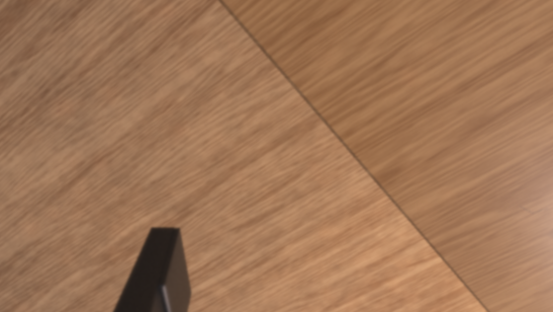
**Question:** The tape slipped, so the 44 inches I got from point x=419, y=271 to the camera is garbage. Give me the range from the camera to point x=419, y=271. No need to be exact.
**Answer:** 52 inches

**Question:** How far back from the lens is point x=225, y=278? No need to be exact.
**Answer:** 53 inches

